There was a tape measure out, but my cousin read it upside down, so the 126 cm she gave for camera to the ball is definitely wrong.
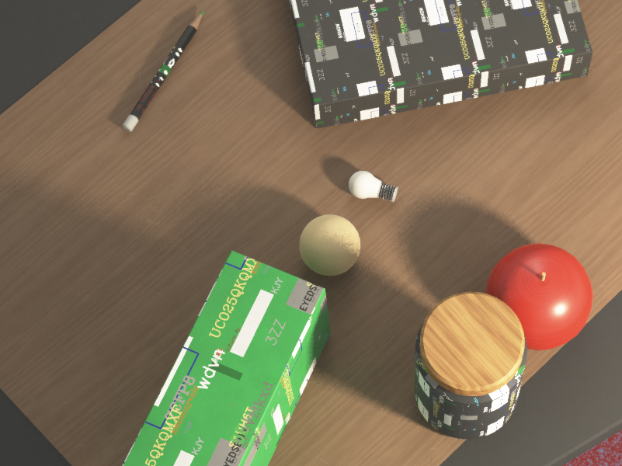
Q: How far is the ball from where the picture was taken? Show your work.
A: Actual size: about 4.1 cm
Endpoints: (300, 245), (359, 245)
Size in pixels = 359 - 300 = 59 px
Focal length: about 1650 px
Depth = focal length * actual size / size in pixels = 1650 * 4.1 / 59 = 114.7 cm
